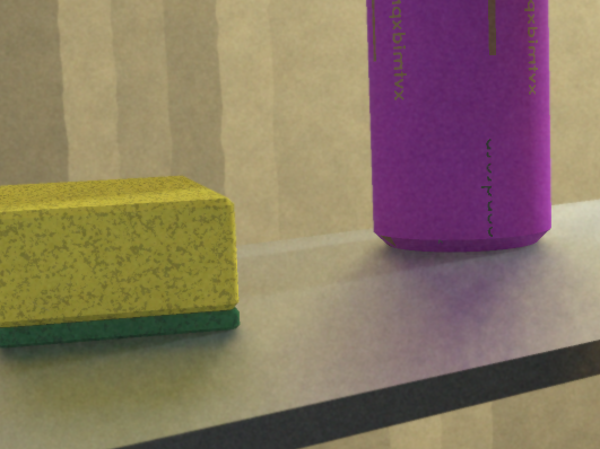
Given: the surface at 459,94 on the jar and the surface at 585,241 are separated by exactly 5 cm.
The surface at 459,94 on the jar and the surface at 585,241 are 5 cm apart.
